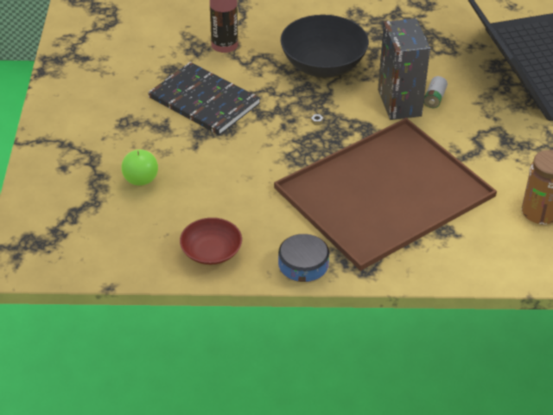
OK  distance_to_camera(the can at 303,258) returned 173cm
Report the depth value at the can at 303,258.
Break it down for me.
Distance ≈ 173.0 cm (your figure)
No estimate is needed, so the answer is 173.0 cm.
